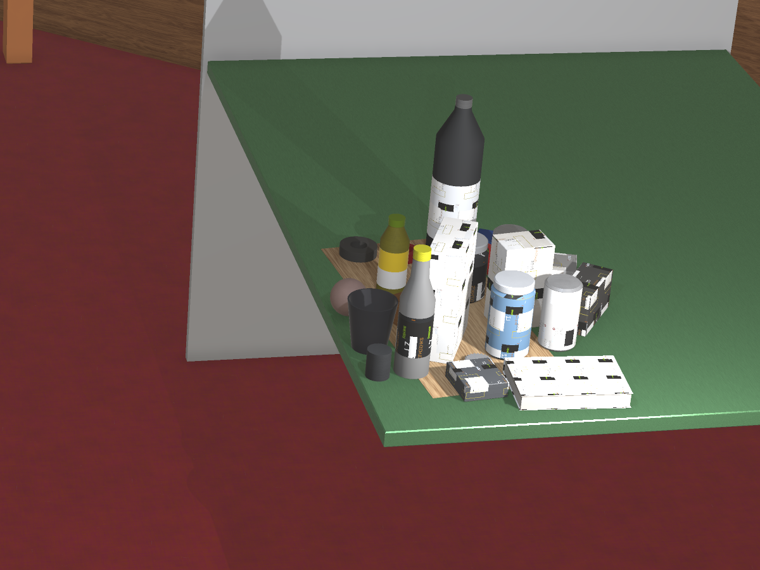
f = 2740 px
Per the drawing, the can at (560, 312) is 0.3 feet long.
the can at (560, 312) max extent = 0.3 feet
